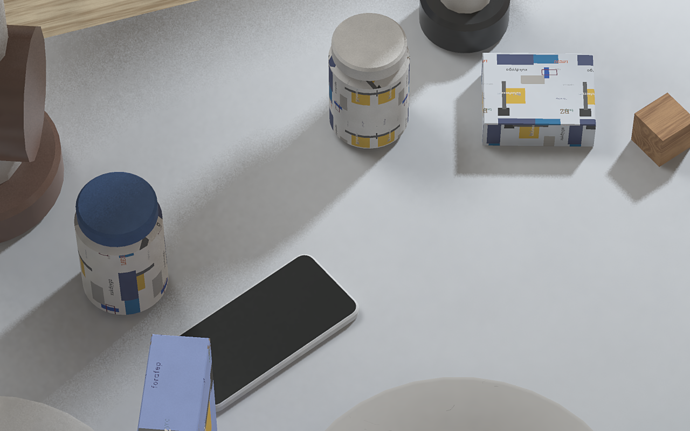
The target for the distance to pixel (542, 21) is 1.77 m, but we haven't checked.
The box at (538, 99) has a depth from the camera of 2.19 m.
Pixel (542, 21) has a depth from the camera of 2.27 m.
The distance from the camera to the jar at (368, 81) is 2.13 m.
